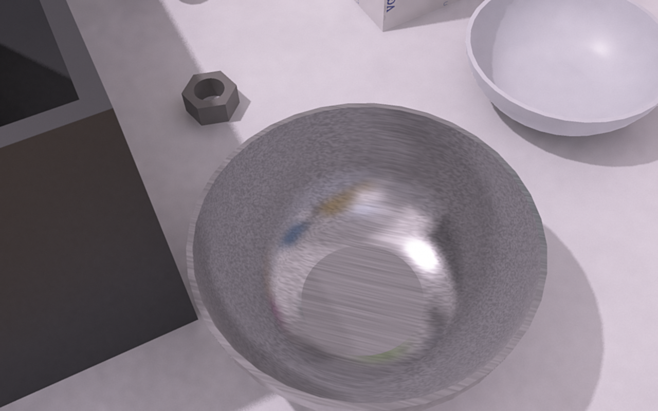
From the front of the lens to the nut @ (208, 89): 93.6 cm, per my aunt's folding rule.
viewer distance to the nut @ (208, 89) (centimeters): 93.6
